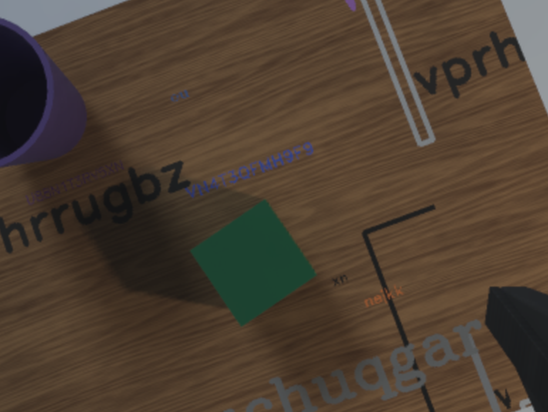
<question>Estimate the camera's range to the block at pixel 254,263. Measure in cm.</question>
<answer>34.8 cm</answer>
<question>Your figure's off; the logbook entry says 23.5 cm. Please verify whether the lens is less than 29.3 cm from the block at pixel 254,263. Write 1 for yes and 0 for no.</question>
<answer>1</answer>
